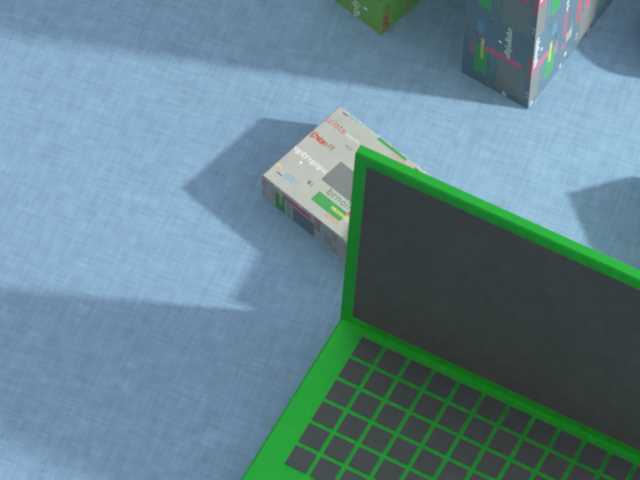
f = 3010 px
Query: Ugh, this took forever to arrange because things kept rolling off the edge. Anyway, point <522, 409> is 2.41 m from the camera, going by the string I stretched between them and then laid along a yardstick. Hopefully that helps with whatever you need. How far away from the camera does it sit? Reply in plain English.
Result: 2.41 m, going by the figure you gave.
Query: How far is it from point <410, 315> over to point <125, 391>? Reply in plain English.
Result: 0.24 m
